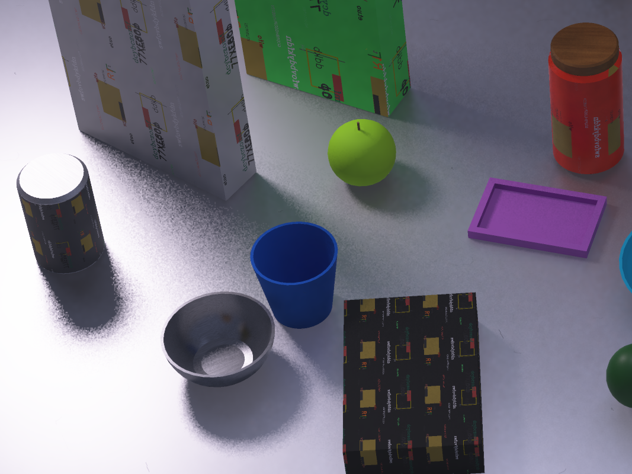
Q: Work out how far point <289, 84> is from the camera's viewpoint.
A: 276 cm.
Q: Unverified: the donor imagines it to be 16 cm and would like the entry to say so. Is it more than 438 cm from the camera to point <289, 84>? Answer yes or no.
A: No.
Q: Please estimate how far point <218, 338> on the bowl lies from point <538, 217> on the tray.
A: 36 cm.
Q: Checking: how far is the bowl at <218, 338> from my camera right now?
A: 251 cm.
